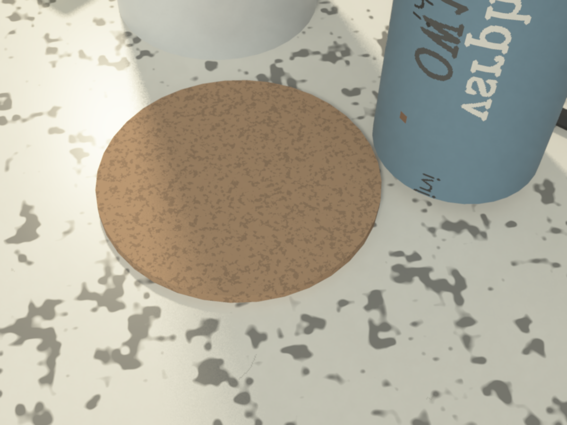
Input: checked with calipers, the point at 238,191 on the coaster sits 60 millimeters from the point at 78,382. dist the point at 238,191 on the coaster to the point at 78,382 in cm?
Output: 6 centimeters
